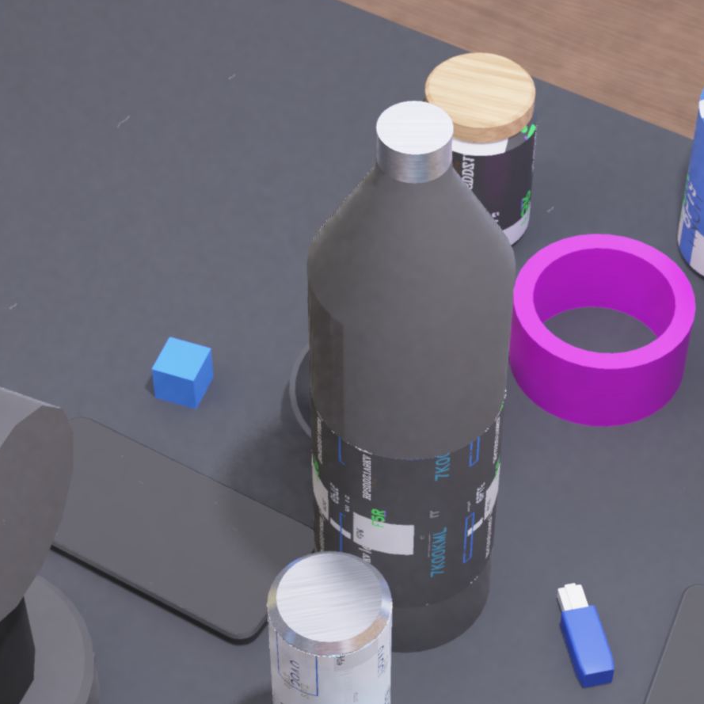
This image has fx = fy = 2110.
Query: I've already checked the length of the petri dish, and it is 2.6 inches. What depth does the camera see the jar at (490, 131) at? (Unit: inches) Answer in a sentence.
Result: The jar at (490, 131) is at a depth of 44.7 inches.
